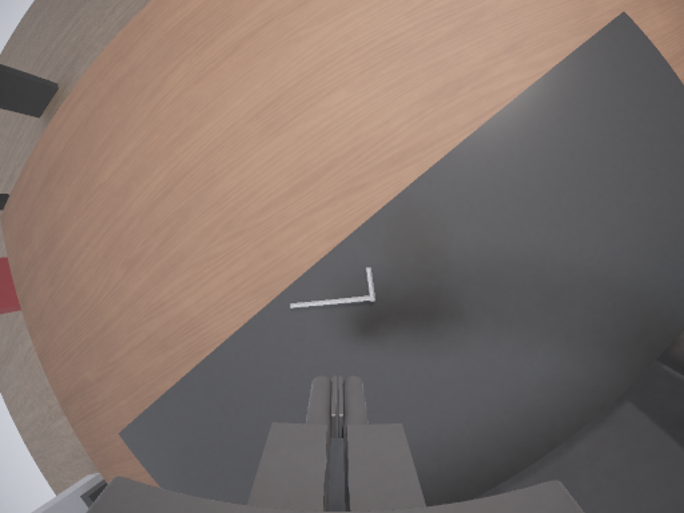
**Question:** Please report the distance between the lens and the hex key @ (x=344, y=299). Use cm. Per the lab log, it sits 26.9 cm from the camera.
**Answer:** 26.9

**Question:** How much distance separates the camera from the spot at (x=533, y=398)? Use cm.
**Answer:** 24.2

